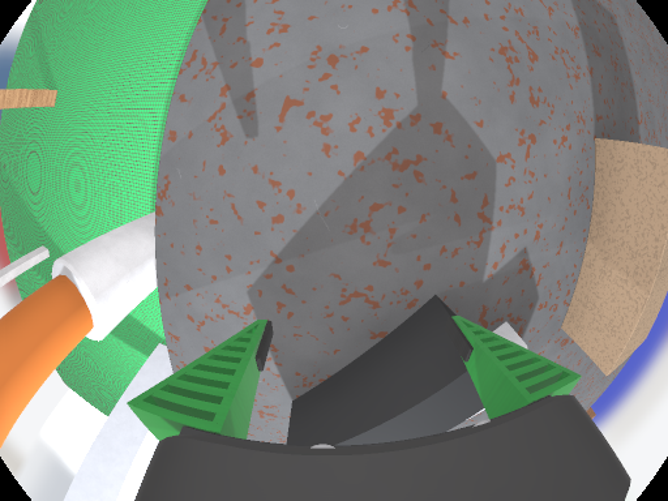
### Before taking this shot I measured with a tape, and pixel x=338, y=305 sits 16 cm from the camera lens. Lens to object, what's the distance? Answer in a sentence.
It's 16 cm away.

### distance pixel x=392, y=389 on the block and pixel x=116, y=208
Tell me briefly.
Straight line: 177.1 cm.

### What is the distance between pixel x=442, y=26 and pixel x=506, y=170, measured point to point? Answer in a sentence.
I get 10.1 cm.

